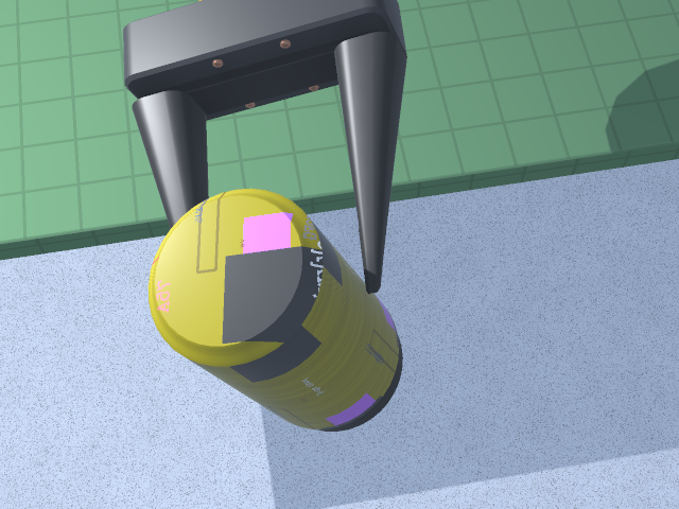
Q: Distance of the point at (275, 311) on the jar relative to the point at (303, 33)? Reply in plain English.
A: About 0.157 m, straight-line.
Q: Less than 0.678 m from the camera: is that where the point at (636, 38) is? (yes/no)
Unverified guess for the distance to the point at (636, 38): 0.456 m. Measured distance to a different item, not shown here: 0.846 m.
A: No
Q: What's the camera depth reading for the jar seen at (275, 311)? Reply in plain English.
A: It's 0.388 m away.
